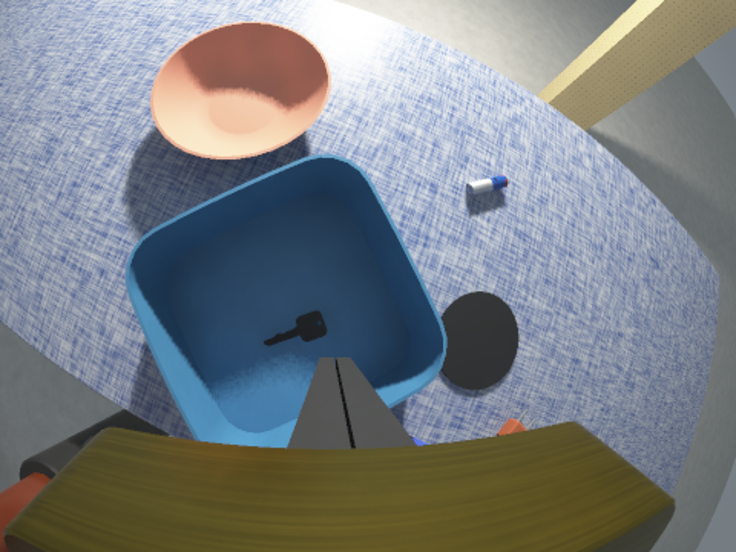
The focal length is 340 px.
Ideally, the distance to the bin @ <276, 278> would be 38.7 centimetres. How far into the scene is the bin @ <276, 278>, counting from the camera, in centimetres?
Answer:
About 29.2 centimetres
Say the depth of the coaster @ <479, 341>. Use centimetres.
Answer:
About 32.5 centimetres
